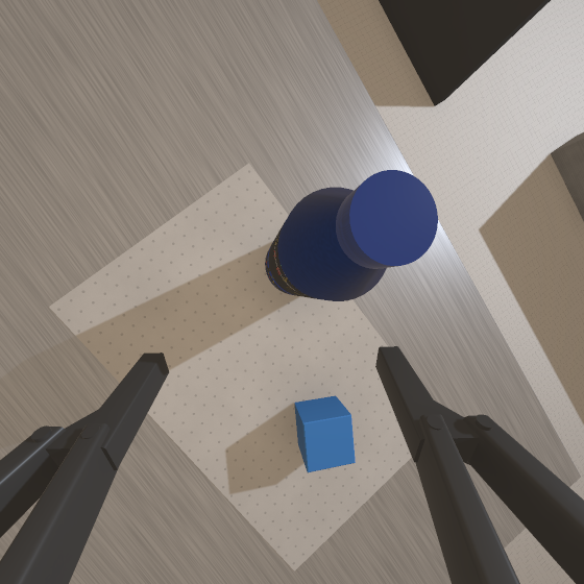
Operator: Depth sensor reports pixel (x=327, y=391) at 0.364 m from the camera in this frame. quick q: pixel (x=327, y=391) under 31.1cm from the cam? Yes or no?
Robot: No.
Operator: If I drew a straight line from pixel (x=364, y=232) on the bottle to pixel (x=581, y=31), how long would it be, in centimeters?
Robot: 302.1cm.
